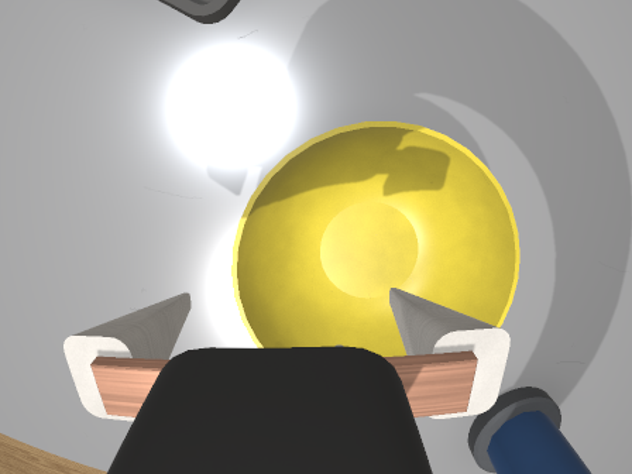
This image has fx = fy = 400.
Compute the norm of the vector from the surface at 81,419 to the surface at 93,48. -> about 32.3 cm
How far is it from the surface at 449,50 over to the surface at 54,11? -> about 29.4 cm
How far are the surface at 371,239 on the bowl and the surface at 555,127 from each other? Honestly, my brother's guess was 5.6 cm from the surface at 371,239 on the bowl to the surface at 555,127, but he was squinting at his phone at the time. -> about 16.3 cm
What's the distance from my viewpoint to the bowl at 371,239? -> about 26.7 cm
